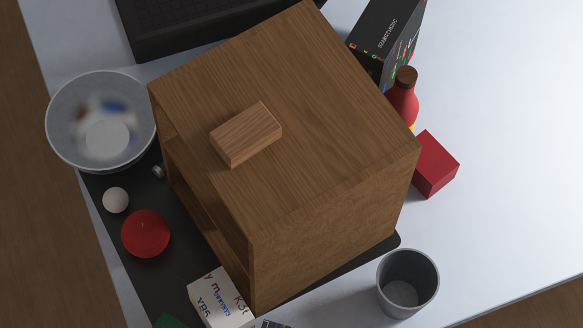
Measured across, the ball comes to 0.04 meters.
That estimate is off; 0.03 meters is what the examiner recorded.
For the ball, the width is 0.03 meters.
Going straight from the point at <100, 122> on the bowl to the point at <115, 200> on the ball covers 0.12 meters.
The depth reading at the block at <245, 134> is 0.95 meters.
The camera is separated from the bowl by 1.25 meters.
